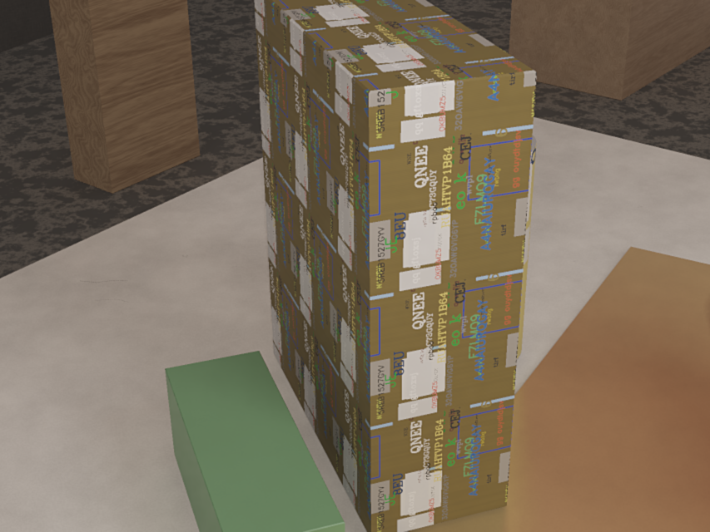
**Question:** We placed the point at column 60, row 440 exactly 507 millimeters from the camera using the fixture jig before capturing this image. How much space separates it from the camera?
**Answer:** 507 millimeters

